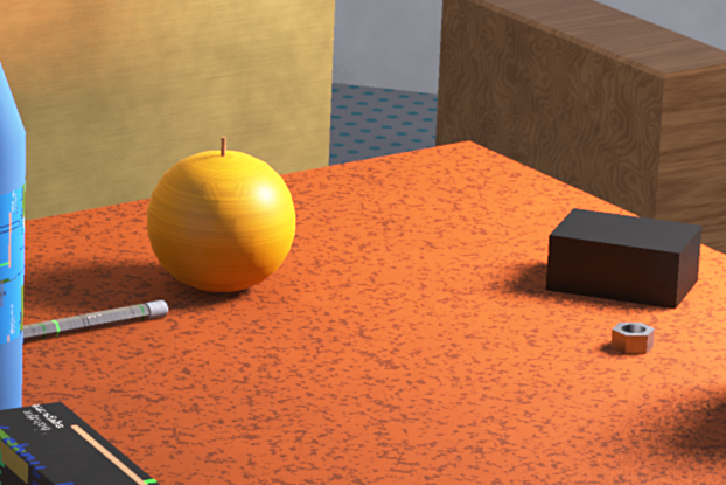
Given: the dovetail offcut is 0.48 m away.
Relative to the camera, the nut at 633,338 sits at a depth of 2.13 m.
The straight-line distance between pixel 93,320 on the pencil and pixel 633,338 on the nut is 0.27 m.
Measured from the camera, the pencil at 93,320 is 2.13 m away.
